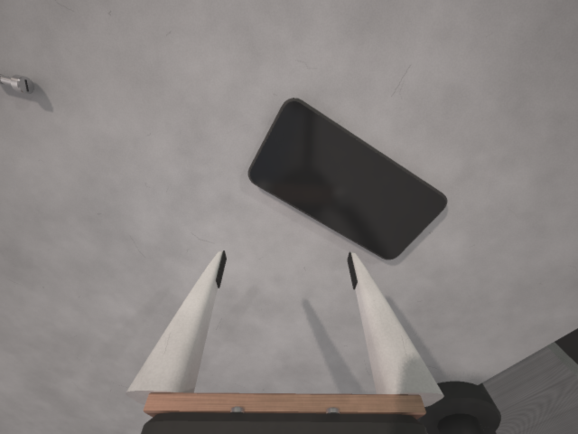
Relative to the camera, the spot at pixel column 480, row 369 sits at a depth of 26.7cm.
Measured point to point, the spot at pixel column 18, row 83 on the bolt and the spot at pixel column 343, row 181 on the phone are 23.1cm apart.
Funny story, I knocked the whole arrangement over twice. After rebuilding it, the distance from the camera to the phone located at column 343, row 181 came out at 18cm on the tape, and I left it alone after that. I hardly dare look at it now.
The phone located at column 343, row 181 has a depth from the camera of 18cm.
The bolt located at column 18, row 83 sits 16.6cm from the camera.
